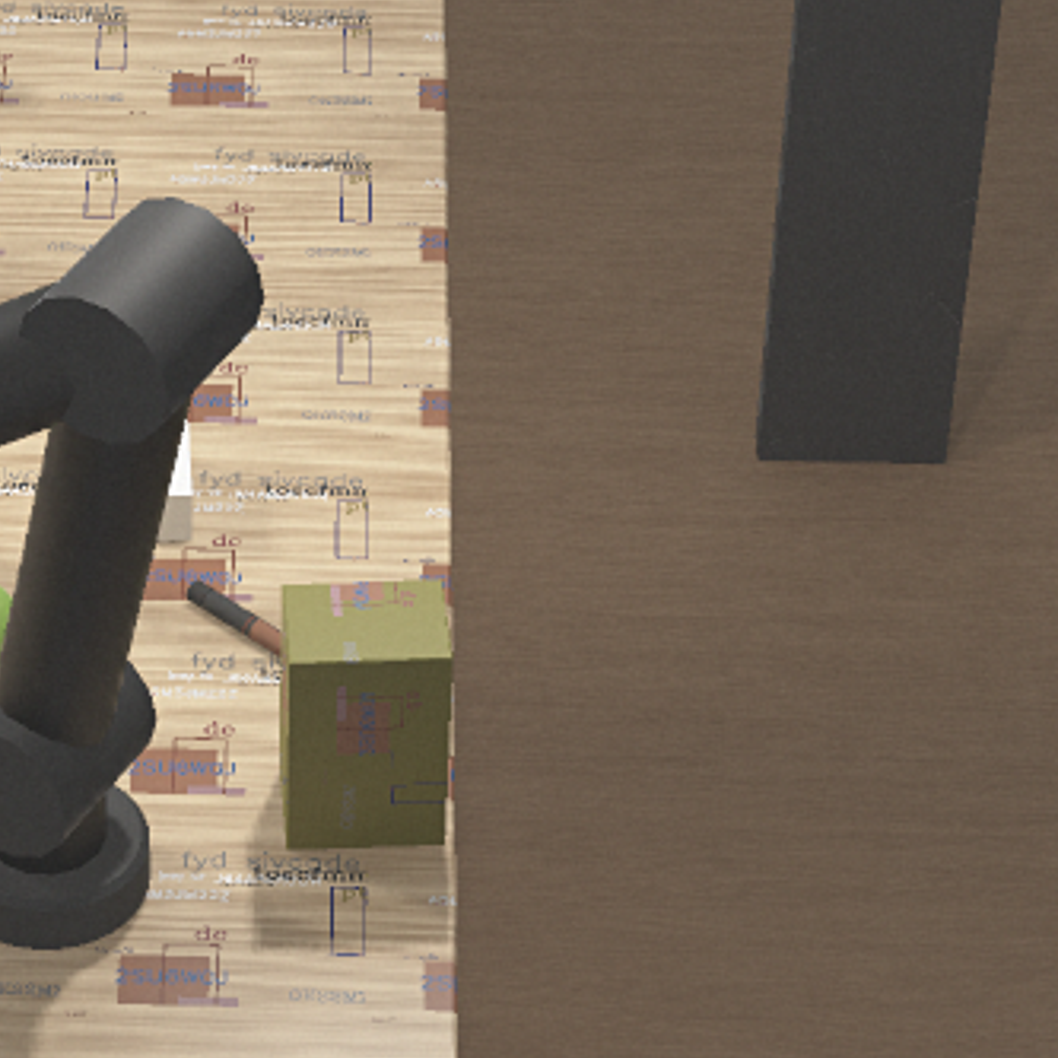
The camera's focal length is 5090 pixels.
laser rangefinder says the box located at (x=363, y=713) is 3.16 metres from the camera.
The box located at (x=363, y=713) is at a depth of 3.16 metres.
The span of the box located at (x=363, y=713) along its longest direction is 0.17 metres.
